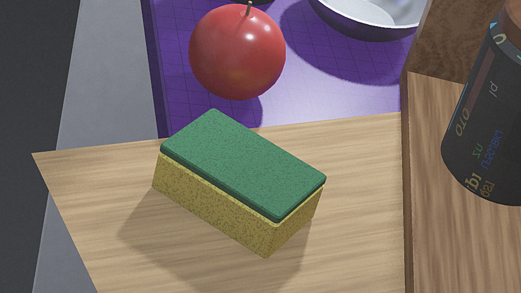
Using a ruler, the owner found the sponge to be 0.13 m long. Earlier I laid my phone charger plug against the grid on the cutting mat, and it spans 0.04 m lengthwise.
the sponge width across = 0.086 m
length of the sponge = 0.13 m
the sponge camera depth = 0.99 m
